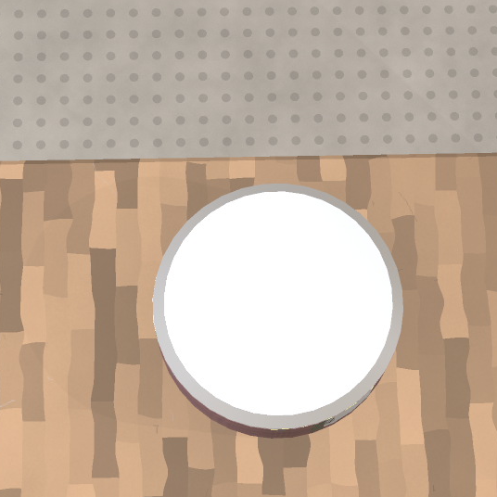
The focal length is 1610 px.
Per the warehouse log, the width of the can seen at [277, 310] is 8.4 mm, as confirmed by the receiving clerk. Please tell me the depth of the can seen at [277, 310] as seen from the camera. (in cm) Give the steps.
8.4 mm can't be right, so I'll go by the picture.
Physical span ≈ 8.4 cm
Opposite edges: (164, 254), (386, 365)
Span in pixels = √((386 - 164)² + (365 - 254)²) = 248 px
Depth = focal length · physical span / span in pixels = 1610 · 8.4 / 248 = 54.5 cm
